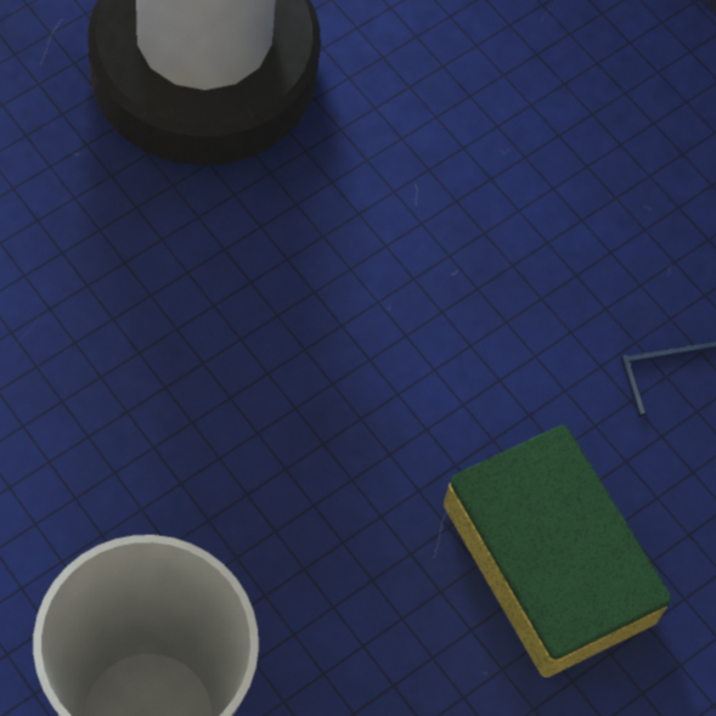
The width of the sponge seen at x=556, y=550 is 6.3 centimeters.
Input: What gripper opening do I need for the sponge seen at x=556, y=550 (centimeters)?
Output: Using the given value, 6.3 centimeters.
